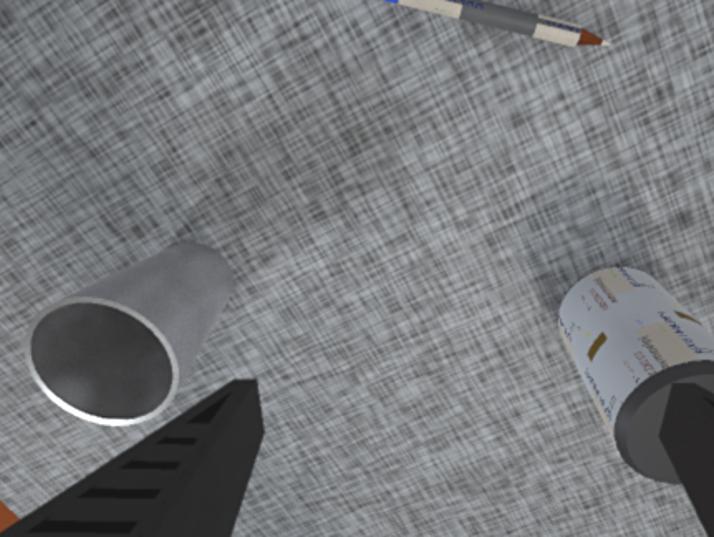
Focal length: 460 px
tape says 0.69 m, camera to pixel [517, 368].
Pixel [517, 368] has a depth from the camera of 0.69 m.
